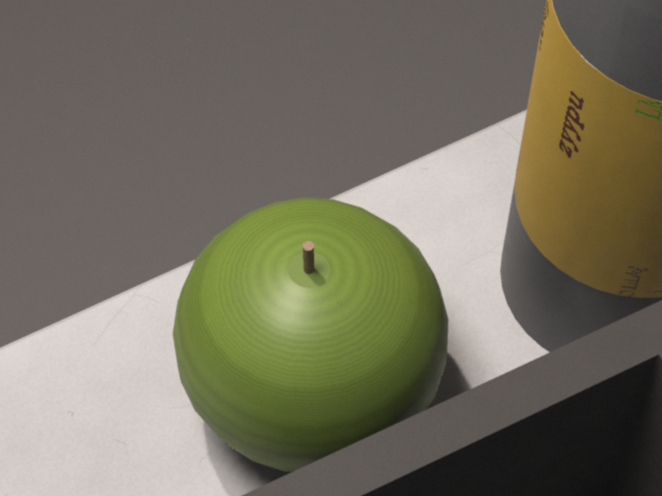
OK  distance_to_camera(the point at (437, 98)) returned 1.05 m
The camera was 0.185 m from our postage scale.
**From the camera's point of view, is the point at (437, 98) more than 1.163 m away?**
No.

